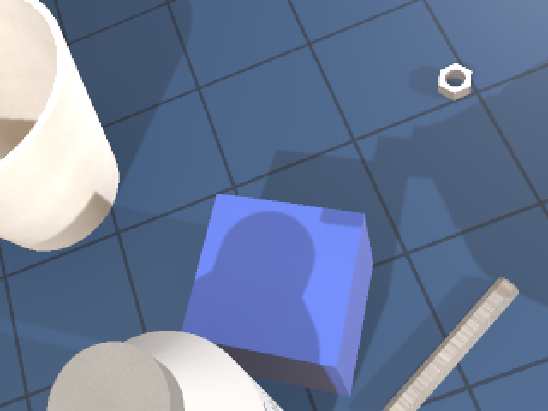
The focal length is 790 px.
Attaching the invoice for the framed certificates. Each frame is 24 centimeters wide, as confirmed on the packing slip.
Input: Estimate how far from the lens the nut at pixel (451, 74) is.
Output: 35.2 centimeters
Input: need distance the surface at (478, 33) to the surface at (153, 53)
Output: 15.3 centimeters
